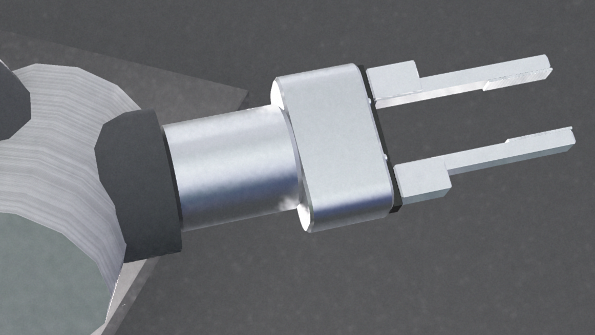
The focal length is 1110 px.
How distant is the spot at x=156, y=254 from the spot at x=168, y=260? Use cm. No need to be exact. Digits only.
170
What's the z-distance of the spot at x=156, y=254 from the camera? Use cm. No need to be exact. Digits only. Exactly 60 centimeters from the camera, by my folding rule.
60
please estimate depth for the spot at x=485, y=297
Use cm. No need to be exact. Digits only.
225
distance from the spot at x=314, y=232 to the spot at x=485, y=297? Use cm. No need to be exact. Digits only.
38
